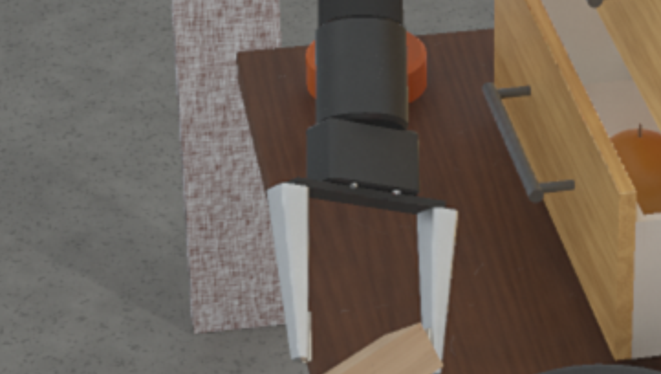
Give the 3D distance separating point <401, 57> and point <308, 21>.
2.41 m
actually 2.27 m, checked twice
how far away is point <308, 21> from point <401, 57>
2.27 m
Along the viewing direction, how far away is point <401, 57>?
1.86 m
